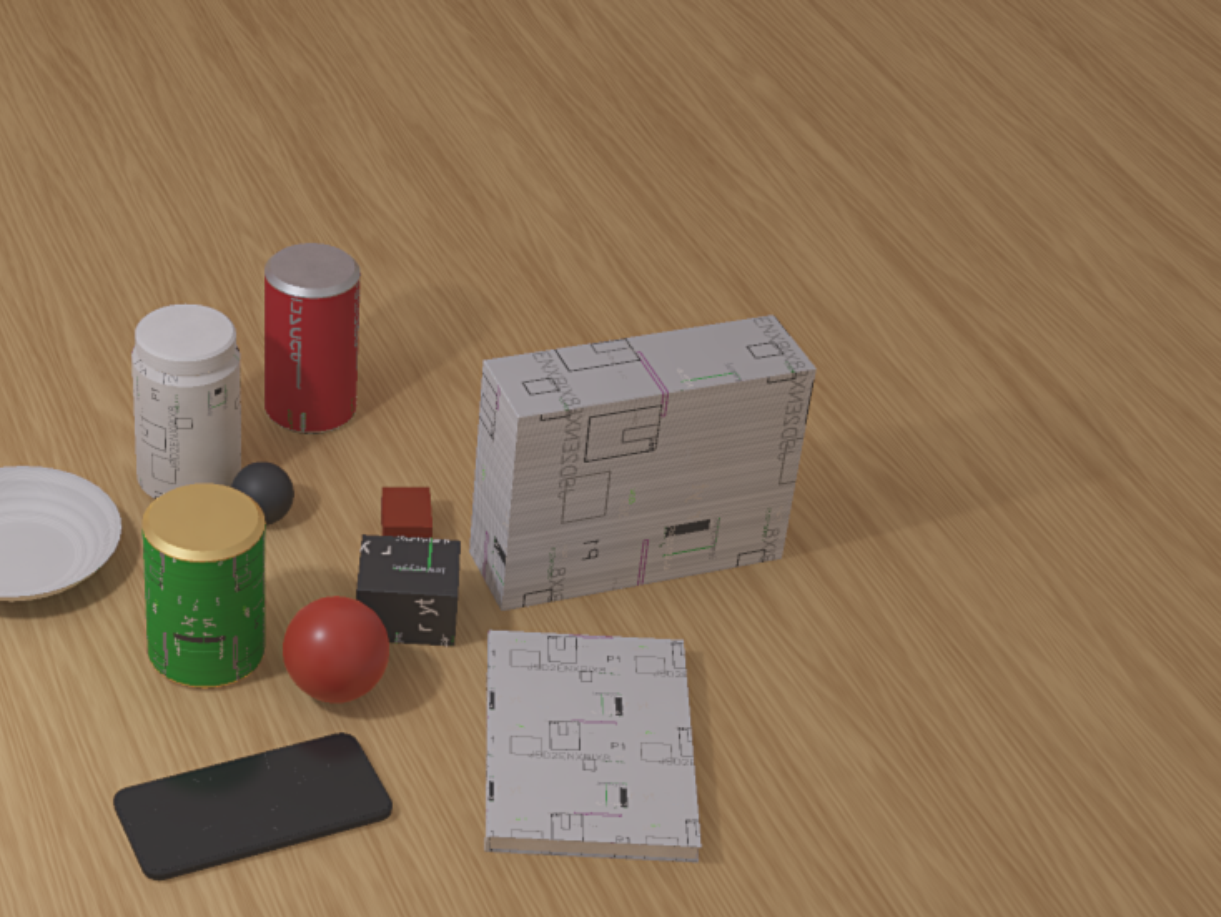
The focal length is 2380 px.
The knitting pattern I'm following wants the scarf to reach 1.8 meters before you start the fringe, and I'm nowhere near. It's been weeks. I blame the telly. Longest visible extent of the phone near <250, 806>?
0.15 meters.
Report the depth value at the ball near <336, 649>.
1.43 meters.
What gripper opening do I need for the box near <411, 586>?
0.06 meters.
